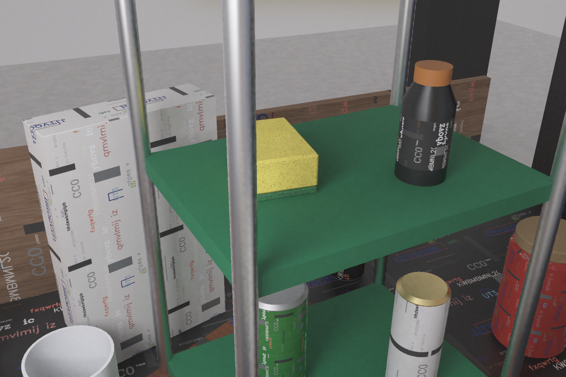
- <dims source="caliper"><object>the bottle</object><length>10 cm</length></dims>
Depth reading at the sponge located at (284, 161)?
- 45 cm
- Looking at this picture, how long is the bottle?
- 10 cm
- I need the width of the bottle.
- 4.2 cm
